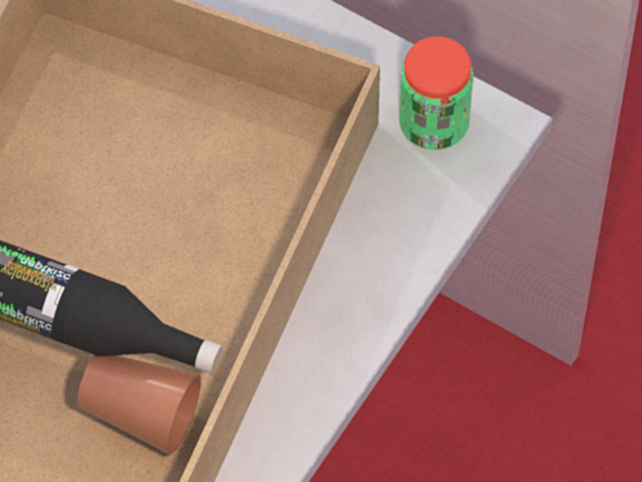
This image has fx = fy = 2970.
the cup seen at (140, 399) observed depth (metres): 2.95
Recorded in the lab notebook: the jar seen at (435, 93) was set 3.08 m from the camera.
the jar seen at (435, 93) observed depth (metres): 3.08
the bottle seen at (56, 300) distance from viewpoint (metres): 2.95
